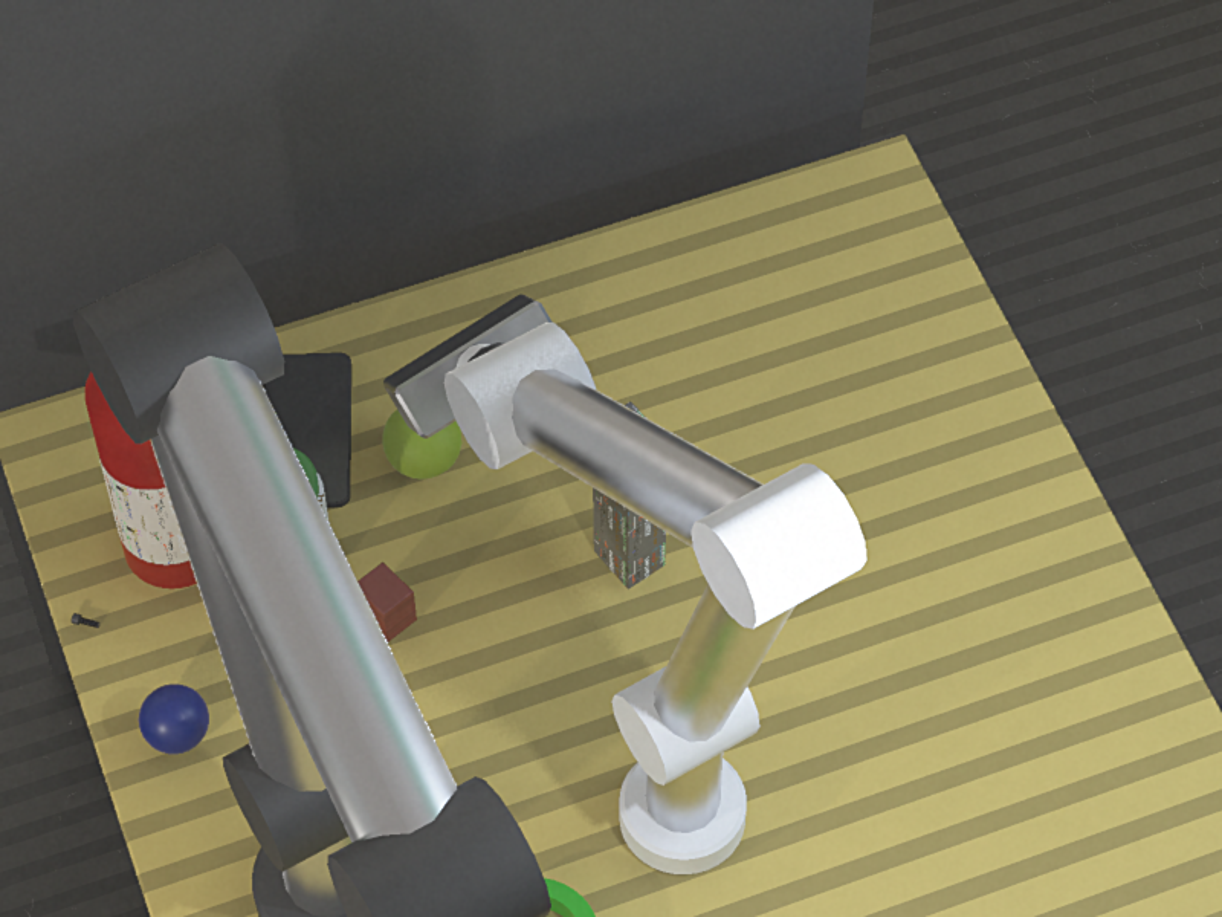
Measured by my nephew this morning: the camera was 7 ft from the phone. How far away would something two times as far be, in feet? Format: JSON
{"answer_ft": 14}

